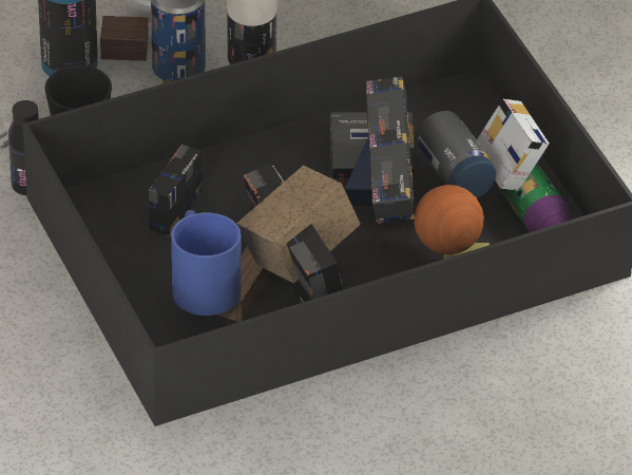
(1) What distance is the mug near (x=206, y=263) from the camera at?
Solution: Around 14ft.
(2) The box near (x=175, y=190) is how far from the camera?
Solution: Around 14ft.
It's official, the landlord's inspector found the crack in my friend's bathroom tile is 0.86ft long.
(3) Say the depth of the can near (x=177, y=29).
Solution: The camera is 15ft from the can near (x=177, y=29).
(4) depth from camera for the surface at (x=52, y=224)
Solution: 14ft from the camera.
